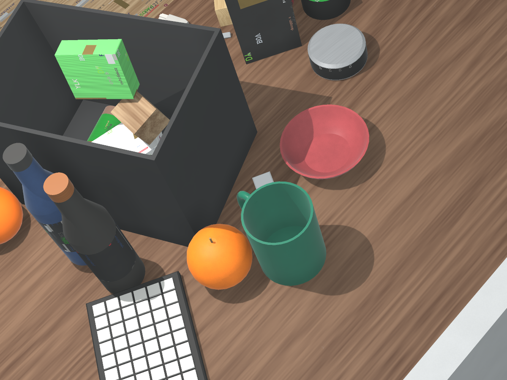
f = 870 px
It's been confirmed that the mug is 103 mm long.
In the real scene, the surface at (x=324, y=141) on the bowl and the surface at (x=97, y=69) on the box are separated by 248 mm, point to point.
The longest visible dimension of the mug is 103 mm.
